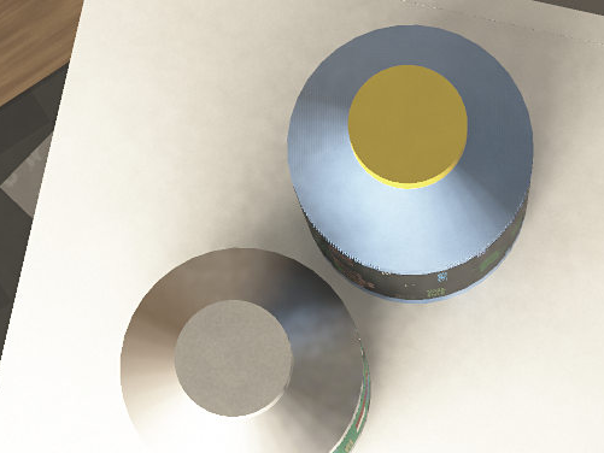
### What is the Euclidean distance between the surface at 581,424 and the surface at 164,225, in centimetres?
Around 13.3 cm, point to point.

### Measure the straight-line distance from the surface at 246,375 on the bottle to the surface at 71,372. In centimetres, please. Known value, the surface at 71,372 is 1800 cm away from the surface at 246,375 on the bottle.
1800 cm can't be right. It looks like about 14.9 cm.

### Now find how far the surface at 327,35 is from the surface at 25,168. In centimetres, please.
Close to 32.4 cm.

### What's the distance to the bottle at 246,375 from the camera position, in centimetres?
I'd say 114.6 cm.

